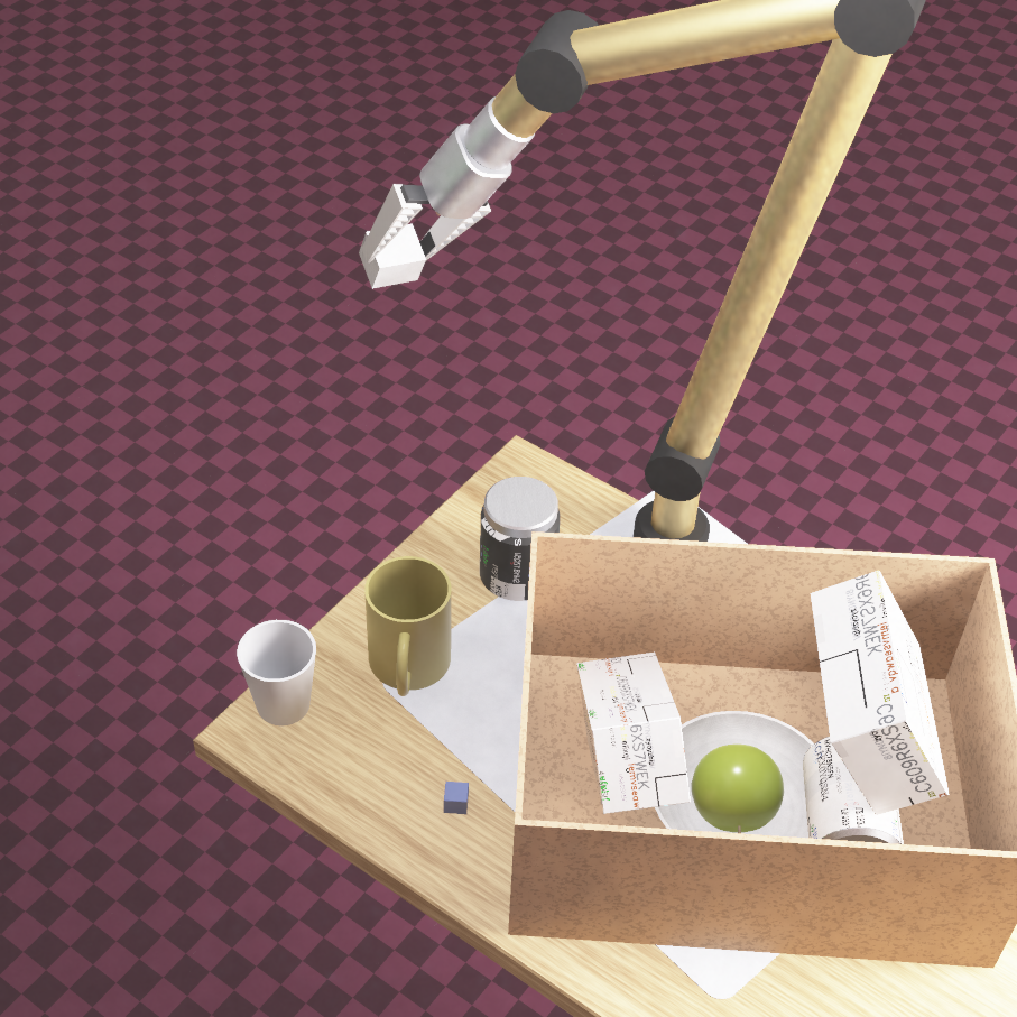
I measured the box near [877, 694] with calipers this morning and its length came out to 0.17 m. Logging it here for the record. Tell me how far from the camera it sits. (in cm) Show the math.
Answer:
True size ~ 17.0 cm, as given
Opposite edges: (852, 579), (898, 808)
Apparent size = sqrt((898 - 852)**2 + (808 - 579)**2) = 234 px
Focal length ~ 1670 px
Depth = focal length * true size / apparent size = 1670 * 17.0 / 234 = 121.3 cm
